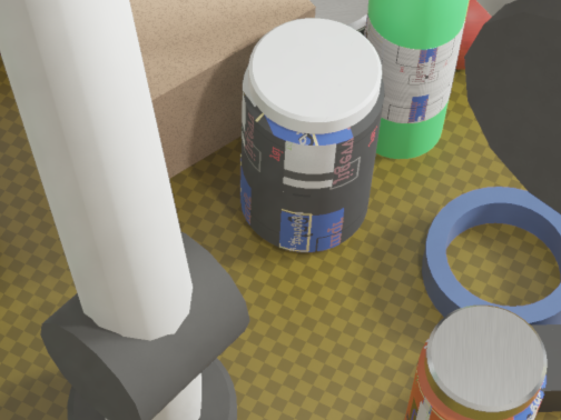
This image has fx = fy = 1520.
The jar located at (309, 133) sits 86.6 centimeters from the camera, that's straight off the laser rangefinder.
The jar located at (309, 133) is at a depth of 86.6 centimeters.
